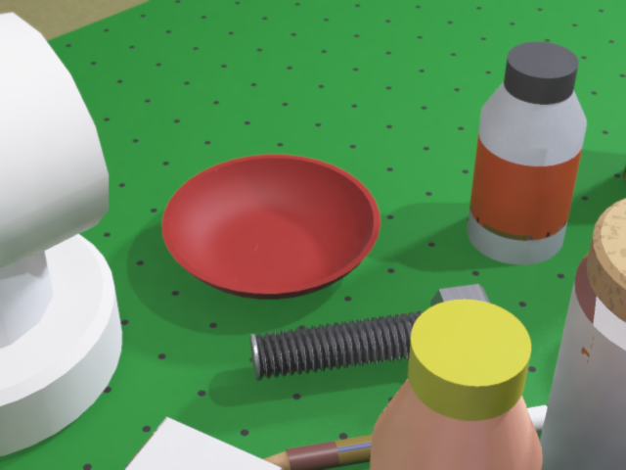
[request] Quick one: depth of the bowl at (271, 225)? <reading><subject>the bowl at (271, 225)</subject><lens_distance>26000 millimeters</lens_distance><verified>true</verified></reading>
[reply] Roughly 509 millimeters. The 26000 millimeters figure must have the wrong number or unit.
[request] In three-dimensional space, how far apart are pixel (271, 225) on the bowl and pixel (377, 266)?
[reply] approximately 56 millimeters
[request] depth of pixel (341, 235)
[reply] approximately 500 millimeters
